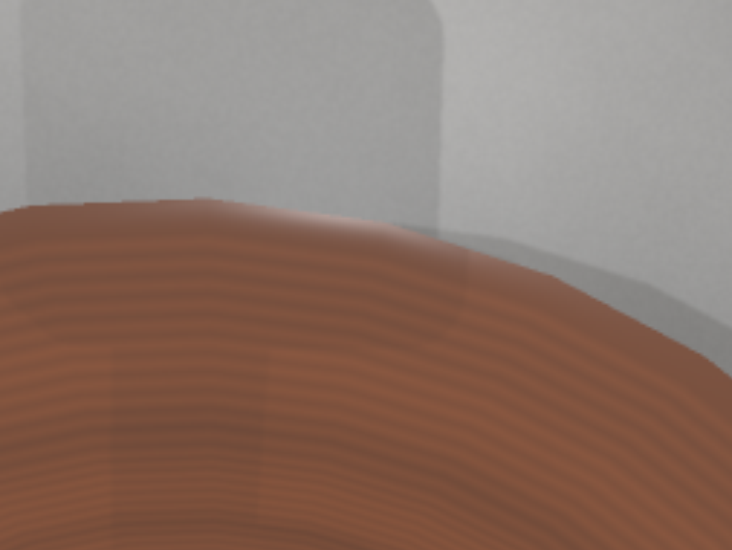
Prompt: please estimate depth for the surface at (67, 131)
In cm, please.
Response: About 11.2 centimeters.

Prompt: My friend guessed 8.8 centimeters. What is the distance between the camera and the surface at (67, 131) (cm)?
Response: About 11.2 centimeters.

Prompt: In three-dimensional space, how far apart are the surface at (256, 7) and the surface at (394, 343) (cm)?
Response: About 3.8 centimeters.

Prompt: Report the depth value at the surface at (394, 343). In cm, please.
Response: About 10.1 centimeters.

